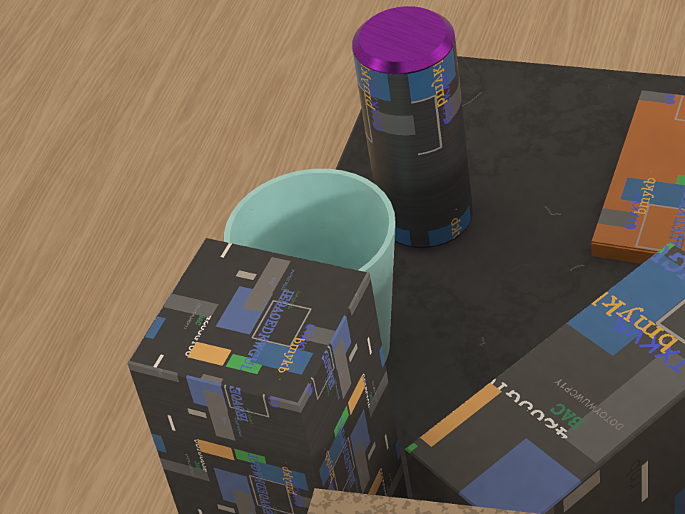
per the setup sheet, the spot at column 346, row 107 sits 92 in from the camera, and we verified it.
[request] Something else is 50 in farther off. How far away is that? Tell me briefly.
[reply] That would be 142 in.
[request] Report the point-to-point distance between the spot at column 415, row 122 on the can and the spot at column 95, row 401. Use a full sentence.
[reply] The spot at column 415, row 122 on the can and the spot at column 95, row 401 are 48.6 in apart.
